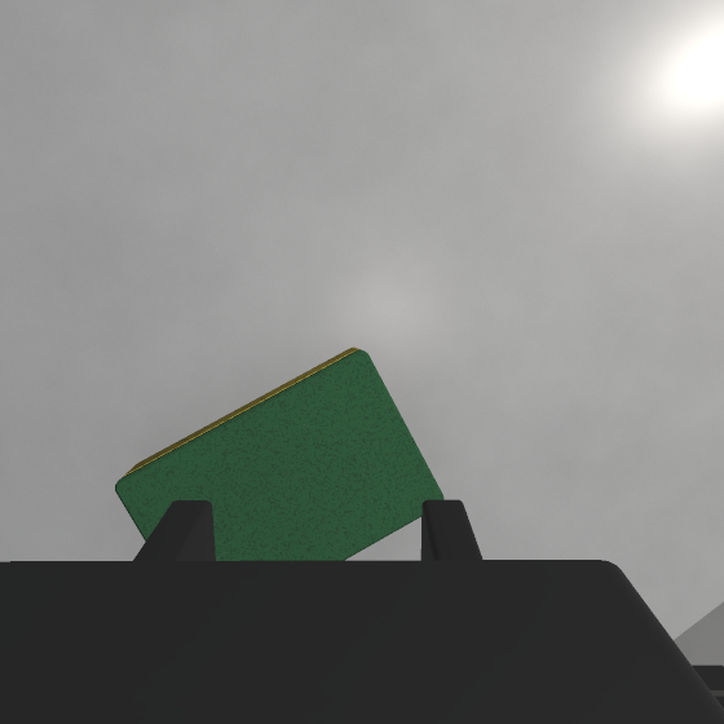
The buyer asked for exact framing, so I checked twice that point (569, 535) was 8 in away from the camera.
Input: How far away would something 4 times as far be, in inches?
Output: 32
